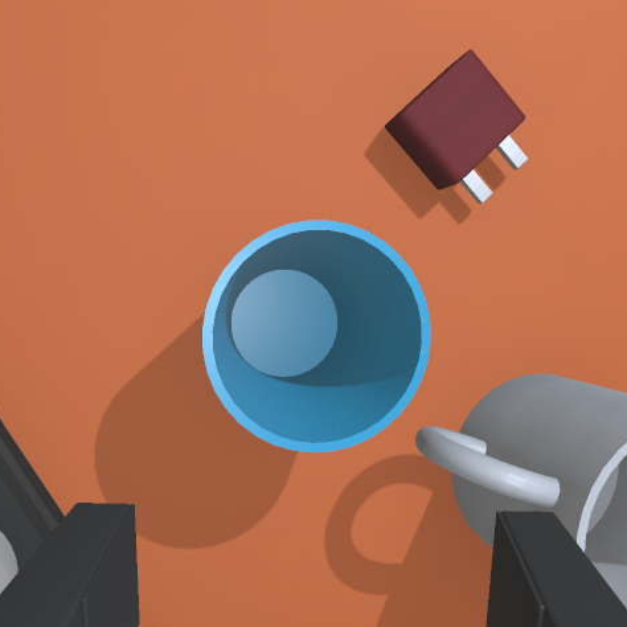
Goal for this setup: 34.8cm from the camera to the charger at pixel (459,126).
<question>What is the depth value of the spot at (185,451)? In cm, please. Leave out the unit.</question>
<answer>28.5</answer>
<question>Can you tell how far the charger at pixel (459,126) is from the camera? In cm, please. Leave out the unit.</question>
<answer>27.4</answer>
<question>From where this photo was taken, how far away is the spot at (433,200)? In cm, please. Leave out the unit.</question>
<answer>30</answer>
